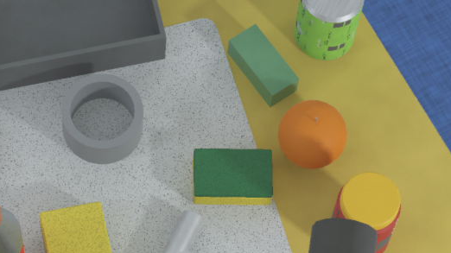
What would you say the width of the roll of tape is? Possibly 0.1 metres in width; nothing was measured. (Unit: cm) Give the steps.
Distance: about 223.2 cm
Edges: (62, 118), (142, 118)
Size in the image = 142 - 62 = 80 px
Focal length: about 1900 px
True size = distance * size in the image / focal length = 223.2 * 80 / 1900 = 9.4 cm
